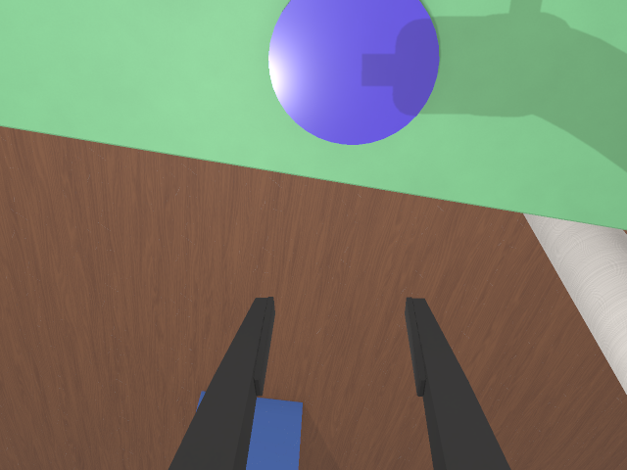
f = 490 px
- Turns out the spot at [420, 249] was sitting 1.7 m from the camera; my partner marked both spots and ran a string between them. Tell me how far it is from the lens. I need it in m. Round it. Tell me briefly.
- Using the given value, 1.7 m.
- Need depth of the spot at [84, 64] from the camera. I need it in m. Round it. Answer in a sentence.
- It's 0.36 m away.
